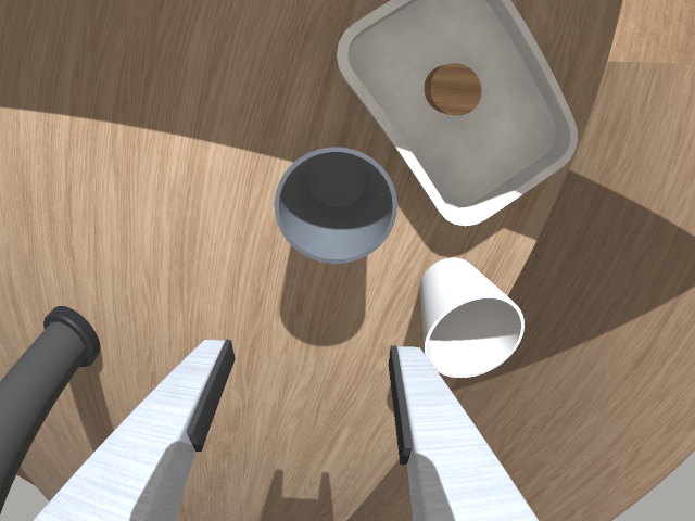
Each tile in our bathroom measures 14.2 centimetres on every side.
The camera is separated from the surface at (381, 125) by 24.6 centimetres.
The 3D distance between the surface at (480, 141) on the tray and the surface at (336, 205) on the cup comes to 13.6 centimetres.
